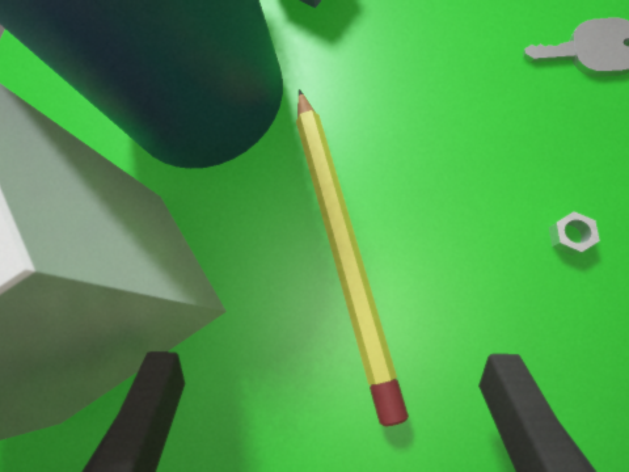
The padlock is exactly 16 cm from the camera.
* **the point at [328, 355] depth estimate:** 15 cm
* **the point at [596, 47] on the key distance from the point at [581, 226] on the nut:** 8 cm
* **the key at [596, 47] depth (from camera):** 16 cm
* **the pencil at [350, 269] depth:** 14 cm
